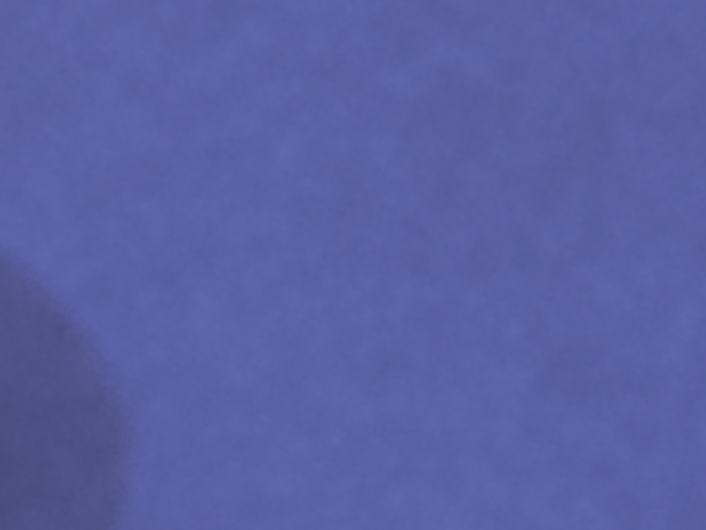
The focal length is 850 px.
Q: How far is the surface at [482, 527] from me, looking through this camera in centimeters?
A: Approx. 10.2 centimeters.
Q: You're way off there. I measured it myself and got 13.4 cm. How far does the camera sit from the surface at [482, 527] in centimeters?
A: 13.4 centimeters.
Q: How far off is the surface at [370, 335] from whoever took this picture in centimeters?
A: Approx. 11.1 centimeters.
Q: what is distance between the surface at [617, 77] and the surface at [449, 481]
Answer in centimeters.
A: Approx. 6.5 centimeters.
